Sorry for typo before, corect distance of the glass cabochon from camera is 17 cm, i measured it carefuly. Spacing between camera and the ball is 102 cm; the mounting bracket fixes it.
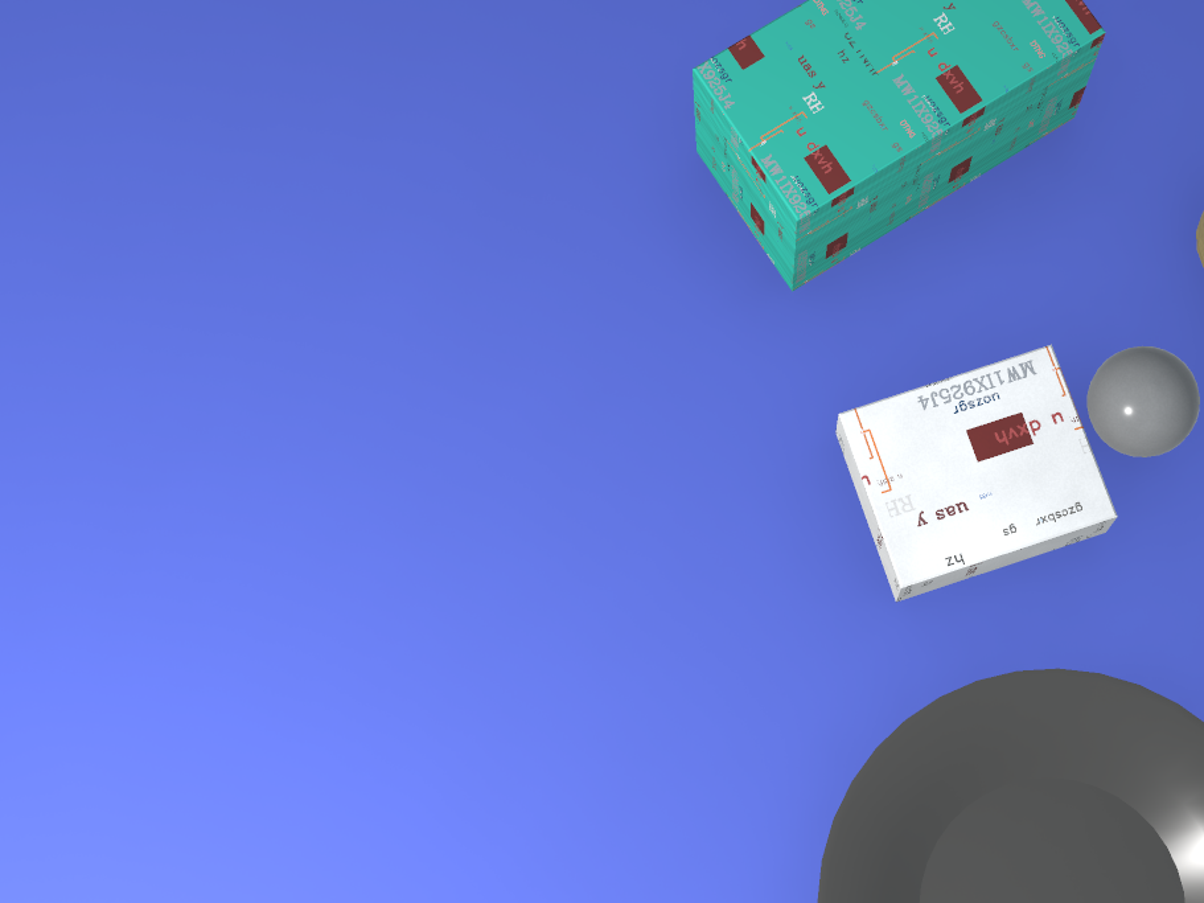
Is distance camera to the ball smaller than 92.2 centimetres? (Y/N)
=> N
